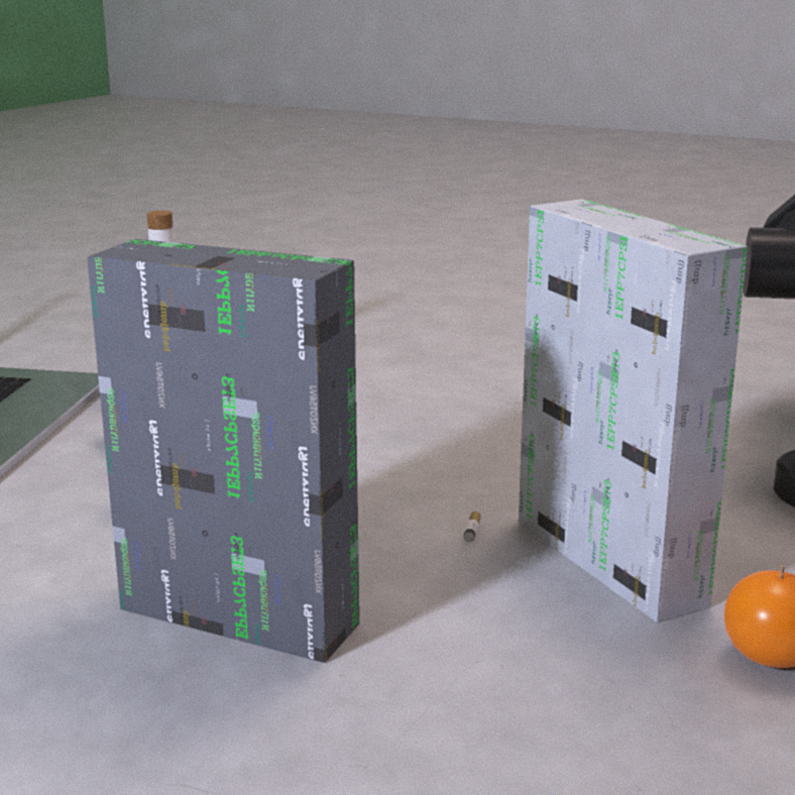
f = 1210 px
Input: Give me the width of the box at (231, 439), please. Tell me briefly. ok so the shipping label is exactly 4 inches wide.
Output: Measured across, the box at (231, 439) comes to 8 inches.
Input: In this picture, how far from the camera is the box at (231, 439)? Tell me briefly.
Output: The camera is separated from the box at (231, 439) by 36 inches.
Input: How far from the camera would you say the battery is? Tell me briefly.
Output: The distance between the lens and the battery is 44 inches.
